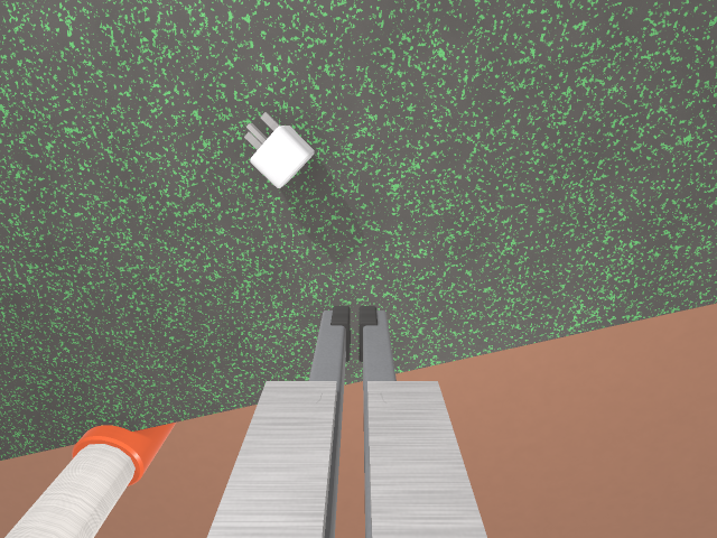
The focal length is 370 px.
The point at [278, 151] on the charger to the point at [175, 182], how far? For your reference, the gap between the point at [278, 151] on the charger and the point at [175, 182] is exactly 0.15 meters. 0.15 meters.
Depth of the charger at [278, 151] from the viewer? 0.364 meters.
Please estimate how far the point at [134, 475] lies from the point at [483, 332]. 0.585 meters.
